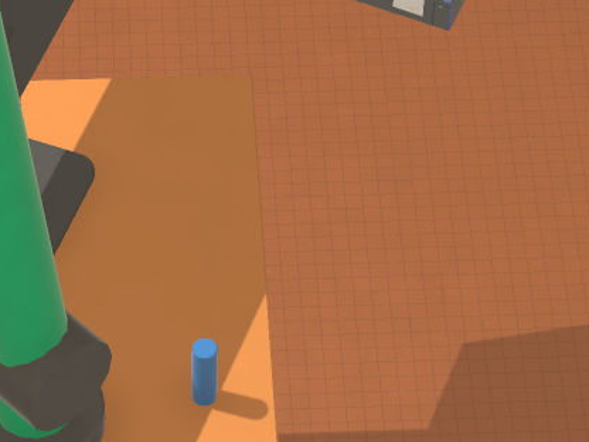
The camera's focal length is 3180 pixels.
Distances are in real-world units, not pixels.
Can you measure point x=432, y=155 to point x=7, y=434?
4.5 feet
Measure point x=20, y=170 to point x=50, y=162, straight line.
2 feet
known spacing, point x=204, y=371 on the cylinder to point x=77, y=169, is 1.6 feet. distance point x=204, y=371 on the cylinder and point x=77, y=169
1.6 feet
